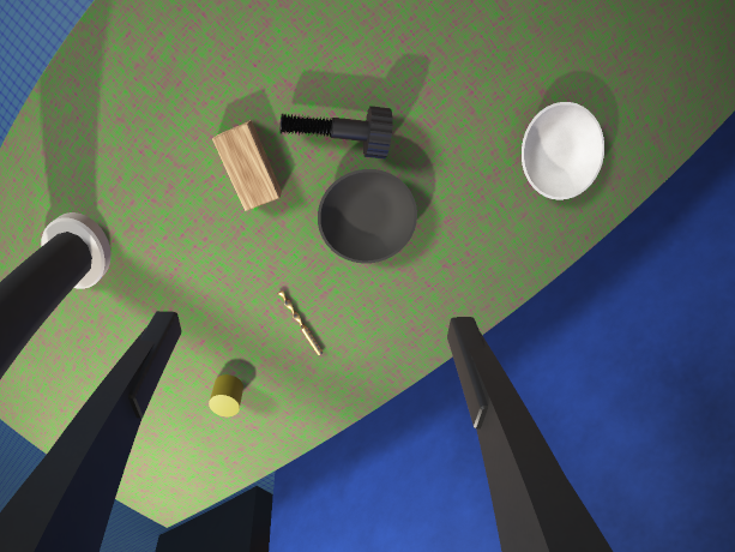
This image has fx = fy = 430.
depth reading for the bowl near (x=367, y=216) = 43.7 cm
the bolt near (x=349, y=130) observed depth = 36.6 cm
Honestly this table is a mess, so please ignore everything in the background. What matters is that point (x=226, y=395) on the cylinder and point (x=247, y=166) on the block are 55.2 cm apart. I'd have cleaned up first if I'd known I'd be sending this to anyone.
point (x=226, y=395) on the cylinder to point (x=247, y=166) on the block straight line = 55.2 cm
